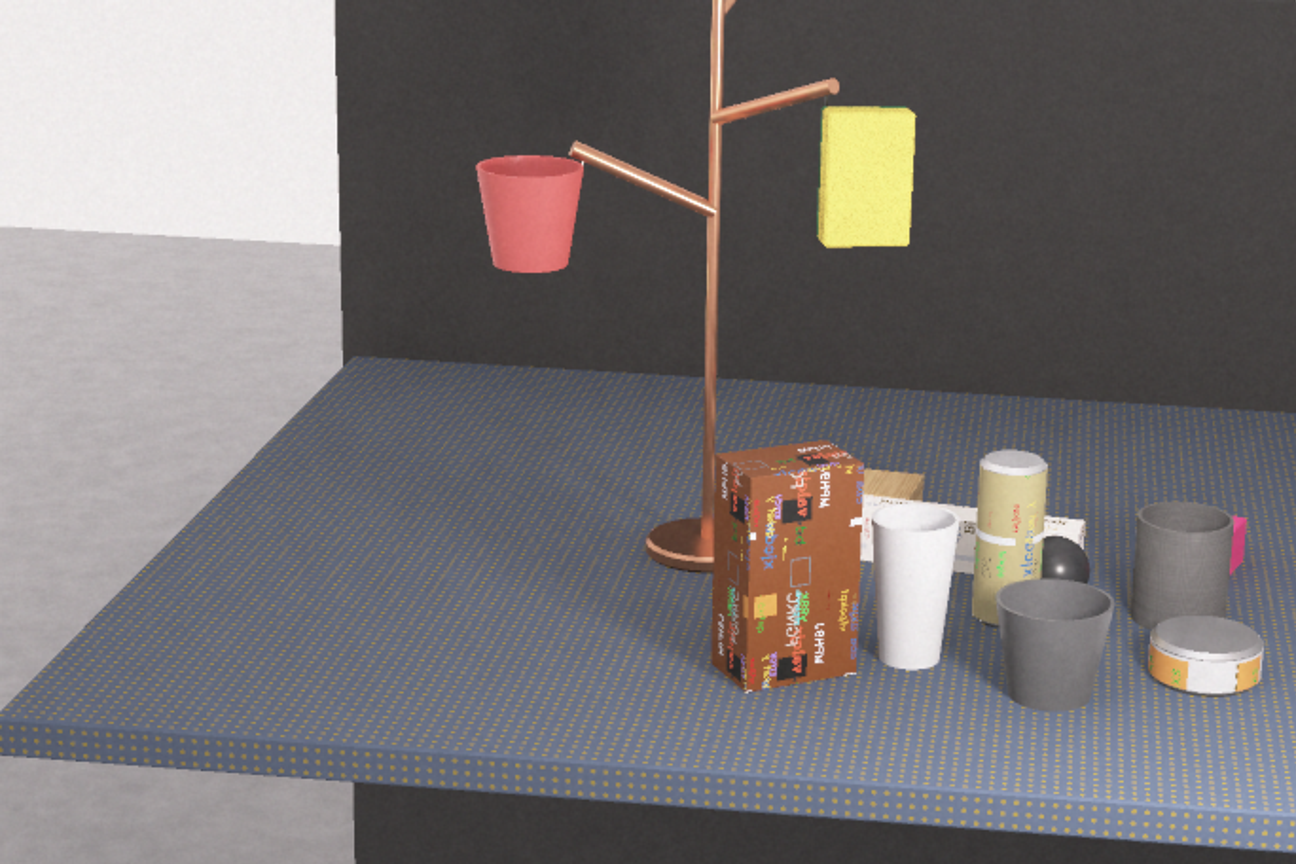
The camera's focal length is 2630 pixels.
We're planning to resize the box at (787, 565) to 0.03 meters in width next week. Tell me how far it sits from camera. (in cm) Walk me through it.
Real size ≈ 10.8 cm
Edge pixels: (713, 564), (859, 568)
Size in the image = √((859 - 713)² + (568 - 564)²) = 146 px
Depth = focal length · real size / size in the image = 2630 · 10.8 / 146 = 194.5 cm
